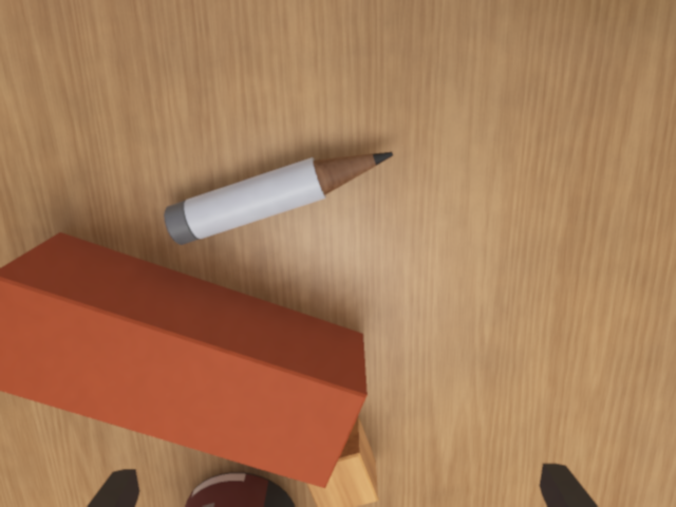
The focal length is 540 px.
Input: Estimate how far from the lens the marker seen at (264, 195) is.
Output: 233 mm
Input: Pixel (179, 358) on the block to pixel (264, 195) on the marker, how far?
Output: 76 mm
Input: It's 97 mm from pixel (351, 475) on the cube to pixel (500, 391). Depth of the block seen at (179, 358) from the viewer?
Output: 236 mm
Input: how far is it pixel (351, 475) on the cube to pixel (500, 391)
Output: 97 mm
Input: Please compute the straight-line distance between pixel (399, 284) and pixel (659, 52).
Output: 163 mm
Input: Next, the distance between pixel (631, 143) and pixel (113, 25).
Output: 250 mm
